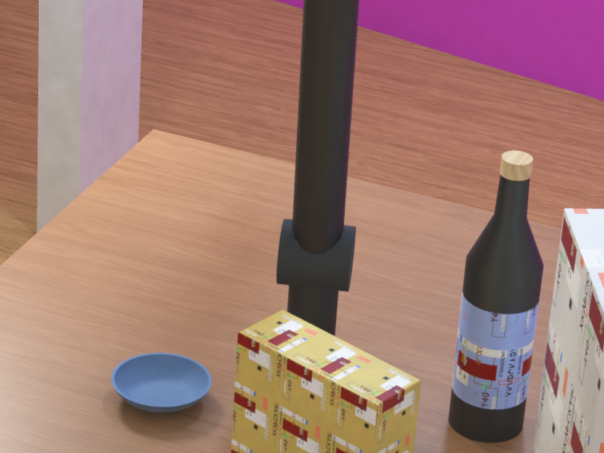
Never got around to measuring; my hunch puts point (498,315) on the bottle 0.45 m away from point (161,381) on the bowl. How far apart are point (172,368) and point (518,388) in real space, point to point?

0.36 m

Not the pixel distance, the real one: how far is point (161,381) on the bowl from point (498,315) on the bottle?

0.36 m

